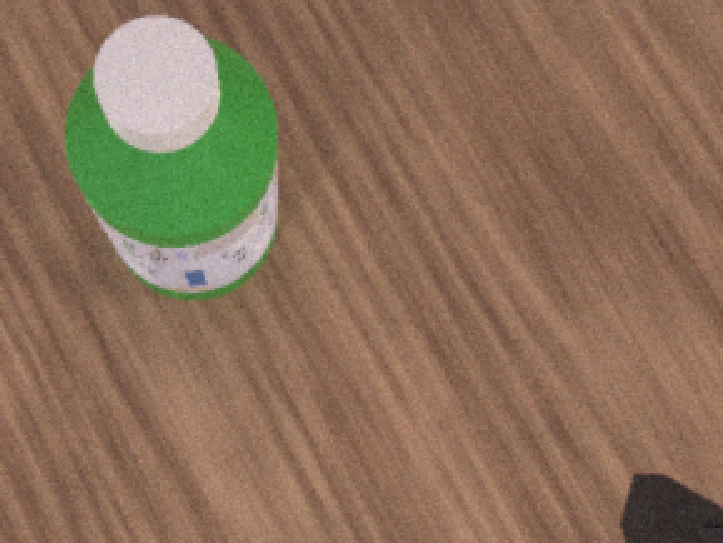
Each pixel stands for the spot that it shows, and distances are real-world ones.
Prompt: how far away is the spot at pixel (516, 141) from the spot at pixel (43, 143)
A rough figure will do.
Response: I'd say 17 cm.

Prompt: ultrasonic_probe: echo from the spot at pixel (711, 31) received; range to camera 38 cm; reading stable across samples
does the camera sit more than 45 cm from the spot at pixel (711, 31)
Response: No

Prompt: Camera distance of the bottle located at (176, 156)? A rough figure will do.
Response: Depth: 25 cm.

